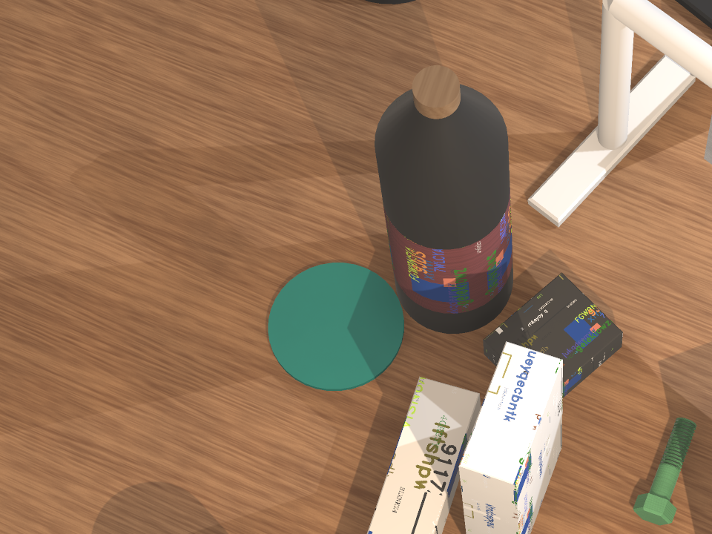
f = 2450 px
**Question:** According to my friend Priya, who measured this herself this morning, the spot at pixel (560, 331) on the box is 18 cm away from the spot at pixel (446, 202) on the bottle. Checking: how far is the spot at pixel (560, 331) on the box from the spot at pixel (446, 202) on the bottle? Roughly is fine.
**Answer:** 18 cm

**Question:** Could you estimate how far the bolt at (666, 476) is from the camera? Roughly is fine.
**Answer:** 147 cm

